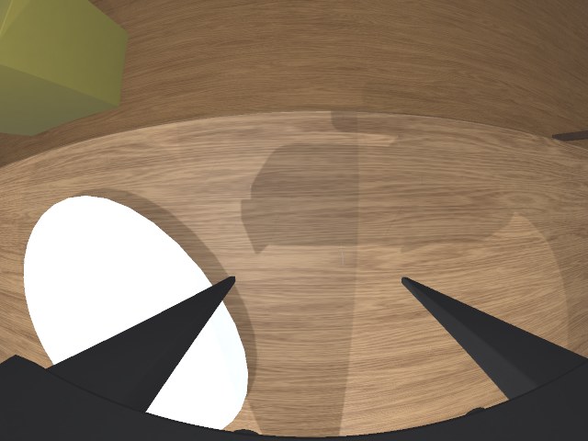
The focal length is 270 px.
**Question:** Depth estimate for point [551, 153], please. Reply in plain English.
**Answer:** It's about 171 millimetres away.

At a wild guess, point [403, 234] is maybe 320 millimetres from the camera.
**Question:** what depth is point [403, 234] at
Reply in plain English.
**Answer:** Maybe 183 millimetres.

